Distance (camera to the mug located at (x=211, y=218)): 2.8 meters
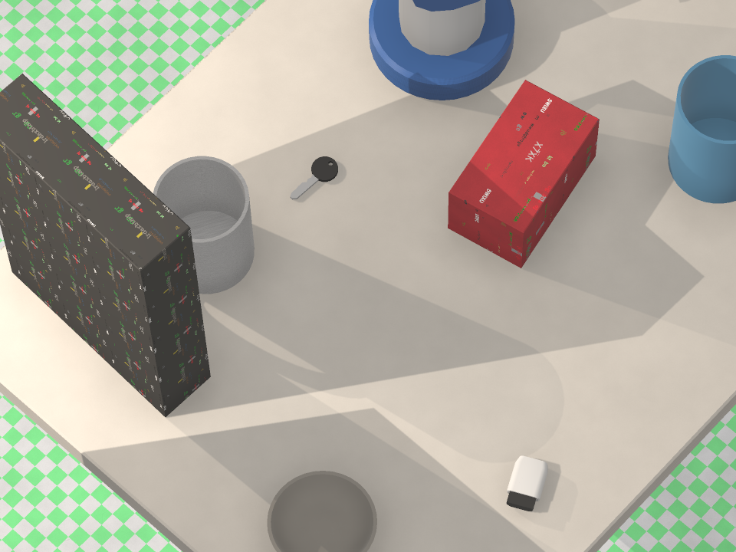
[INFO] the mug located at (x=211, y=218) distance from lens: 2.8 meters
